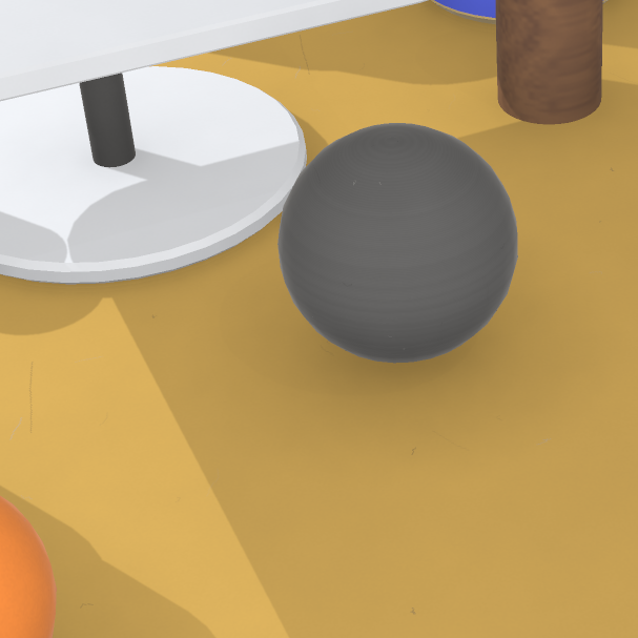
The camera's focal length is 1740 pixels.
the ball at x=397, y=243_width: 0.065 m.
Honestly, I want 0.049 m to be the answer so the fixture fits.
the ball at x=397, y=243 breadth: 0.065 m.
